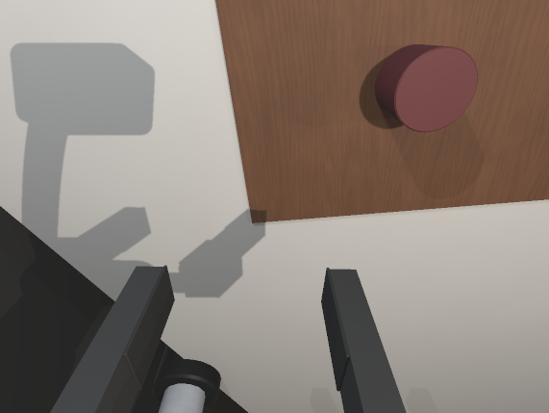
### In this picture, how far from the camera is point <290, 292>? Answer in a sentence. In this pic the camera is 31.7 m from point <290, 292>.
That 31.7 m doesn't fit this picture. I'd estimate 31.7 cm.

